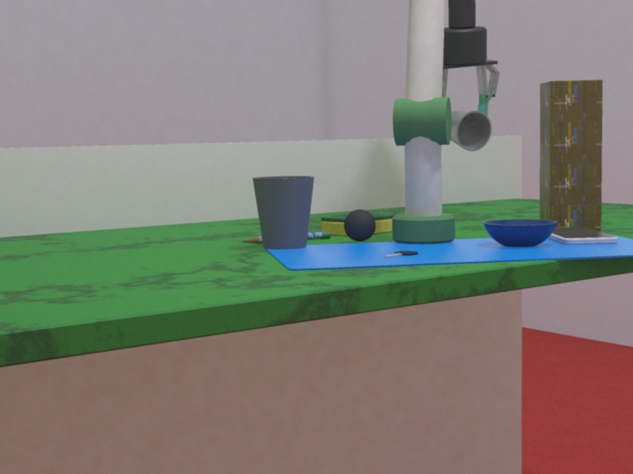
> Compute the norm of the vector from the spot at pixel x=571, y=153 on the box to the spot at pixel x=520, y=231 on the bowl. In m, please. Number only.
0.26
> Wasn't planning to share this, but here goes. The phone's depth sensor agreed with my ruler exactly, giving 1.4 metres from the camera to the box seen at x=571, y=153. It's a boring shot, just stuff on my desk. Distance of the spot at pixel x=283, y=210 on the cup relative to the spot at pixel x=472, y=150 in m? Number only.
0.57
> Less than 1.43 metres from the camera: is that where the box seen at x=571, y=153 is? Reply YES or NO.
YES.
